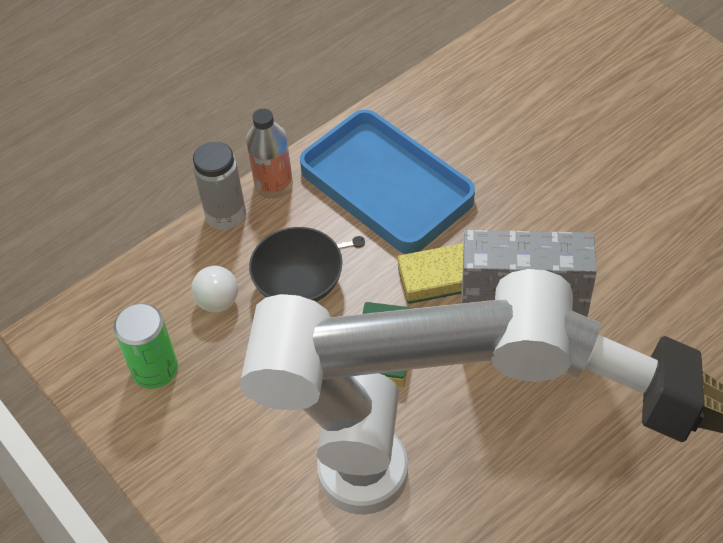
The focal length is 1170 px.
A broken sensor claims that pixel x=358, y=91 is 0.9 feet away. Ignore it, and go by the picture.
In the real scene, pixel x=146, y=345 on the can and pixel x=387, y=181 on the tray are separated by 1.6 feet, point to point.
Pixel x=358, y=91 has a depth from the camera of 10.6 feet.
